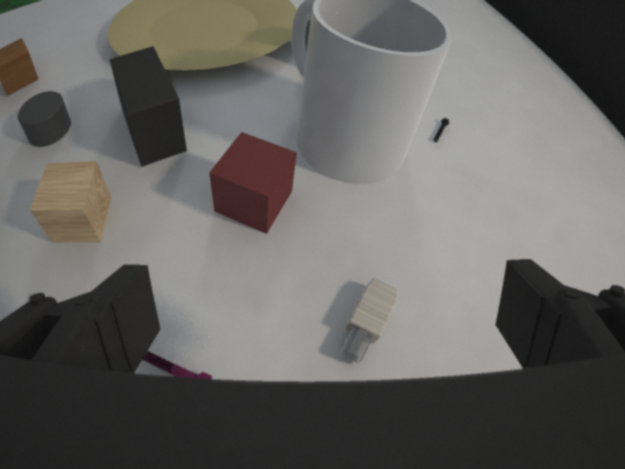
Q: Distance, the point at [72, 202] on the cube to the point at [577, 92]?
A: It's about 50 cm.
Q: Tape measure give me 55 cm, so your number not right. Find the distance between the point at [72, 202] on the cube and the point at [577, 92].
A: 55 cm
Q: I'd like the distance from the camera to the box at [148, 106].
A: 26 cm.
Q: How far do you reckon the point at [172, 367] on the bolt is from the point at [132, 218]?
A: It comes to 11 cm.
